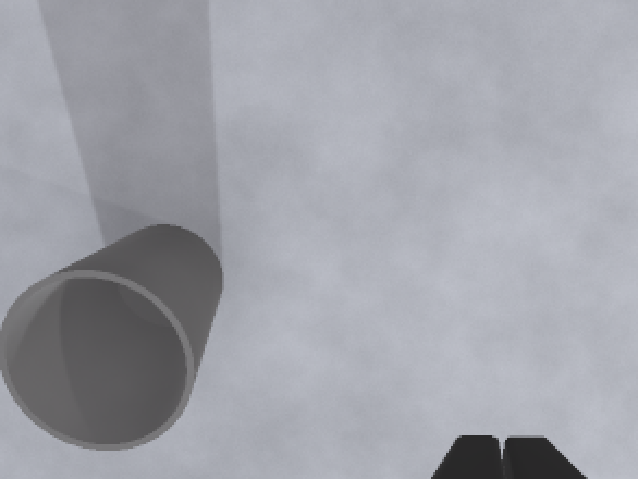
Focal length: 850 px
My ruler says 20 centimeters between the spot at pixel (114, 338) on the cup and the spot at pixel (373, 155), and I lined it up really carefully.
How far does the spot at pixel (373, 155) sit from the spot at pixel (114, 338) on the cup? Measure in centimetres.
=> 20 centimeters
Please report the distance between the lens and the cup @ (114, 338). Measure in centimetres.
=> 55.9 centimeters
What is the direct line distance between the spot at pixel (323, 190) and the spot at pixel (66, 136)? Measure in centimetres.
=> 16.7 centimeters
